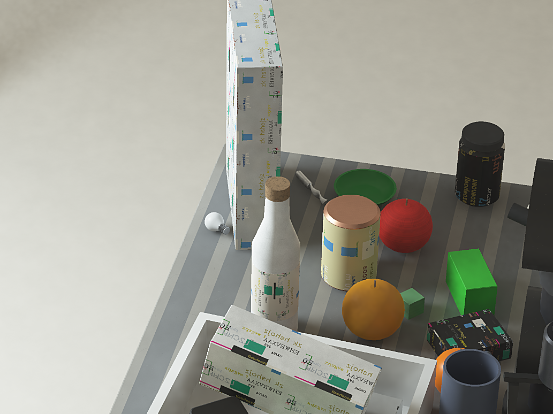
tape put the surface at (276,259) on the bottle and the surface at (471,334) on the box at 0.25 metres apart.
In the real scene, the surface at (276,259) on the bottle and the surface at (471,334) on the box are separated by 0.25 metres, point to point.
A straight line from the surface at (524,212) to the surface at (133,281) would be 1.14 metres long.
